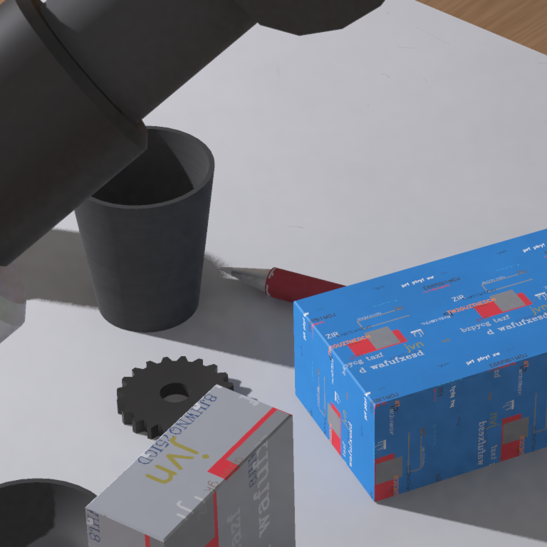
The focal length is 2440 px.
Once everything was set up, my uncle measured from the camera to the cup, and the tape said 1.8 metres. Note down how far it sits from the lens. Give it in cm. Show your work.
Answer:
Depth ≈ 180.0 cm (given)
There's nothing to calculate: the depth is 180.0 cm.
